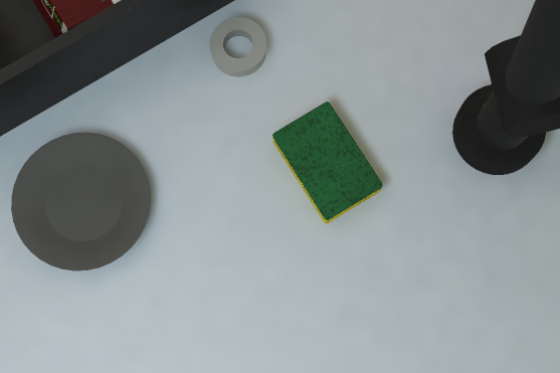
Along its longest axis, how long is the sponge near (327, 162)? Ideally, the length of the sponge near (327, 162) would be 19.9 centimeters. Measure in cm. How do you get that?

Distance ≈ 103.4 cm
Edge pixels: (299, 118), (355, 206)
Size in pixels = √((355 − 299)² + (206 − 118)²) = 104 px
Focal length ≈ 1010 px
Actual size = distance × size in pixels / focal length = 103.4 × 104 / 1010 = 10.6 cm
